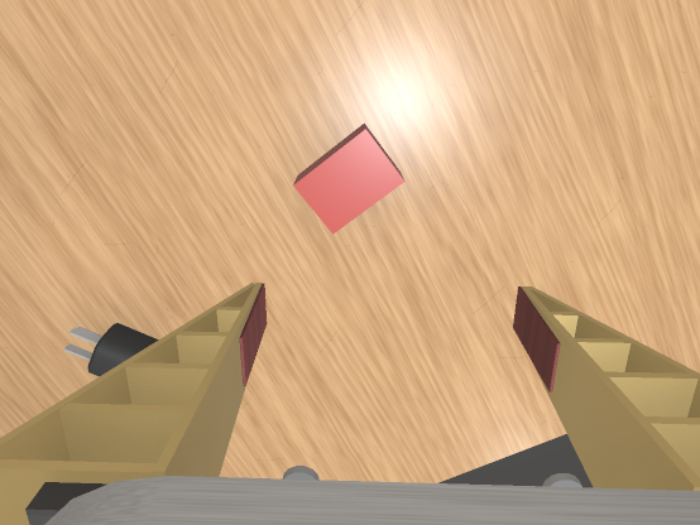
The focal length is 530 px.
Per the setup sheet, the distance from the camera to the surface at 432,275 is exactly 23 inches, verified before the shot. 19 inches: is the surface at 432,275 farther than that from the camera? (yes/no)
Yes.
